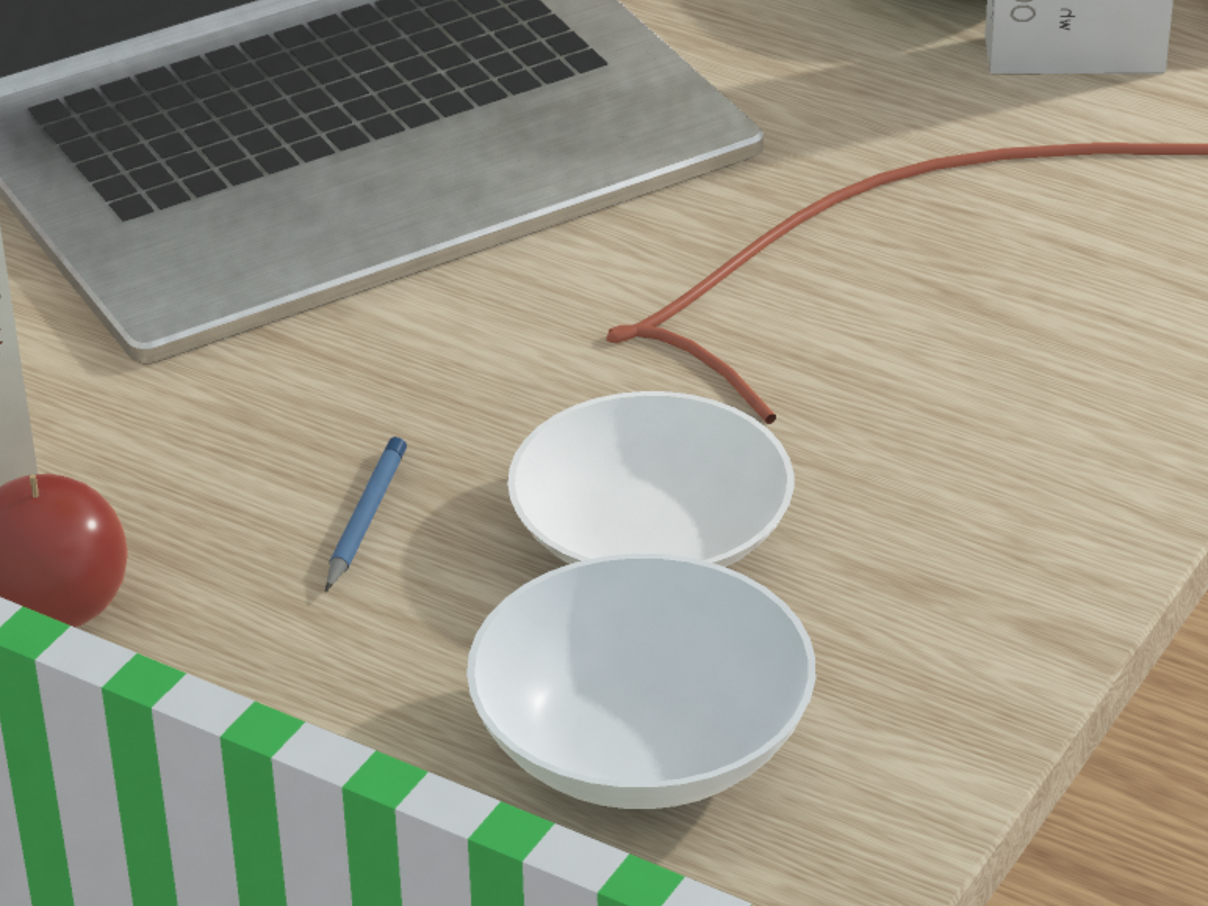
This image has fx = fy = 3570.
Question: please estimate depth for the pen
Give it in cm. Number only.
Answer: 152

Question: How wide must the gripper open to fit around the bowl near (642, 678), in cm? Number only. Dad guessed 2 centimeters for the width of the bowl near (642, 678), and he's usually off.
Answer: 14

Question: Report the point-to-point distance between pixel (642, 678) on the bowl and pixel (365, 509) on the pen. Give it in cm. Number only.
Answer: 16

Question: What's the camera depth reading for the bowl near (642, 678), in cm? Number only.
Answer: 145

